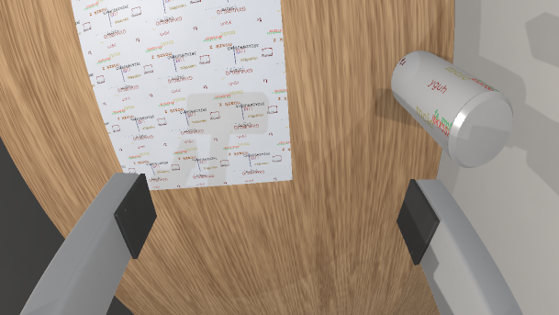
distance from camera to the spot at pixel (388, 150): 32.4 cm
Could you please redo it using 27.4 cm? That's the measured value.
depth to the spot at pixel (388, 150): 27.4 cm
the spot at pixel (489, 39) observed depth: 35.1 cm
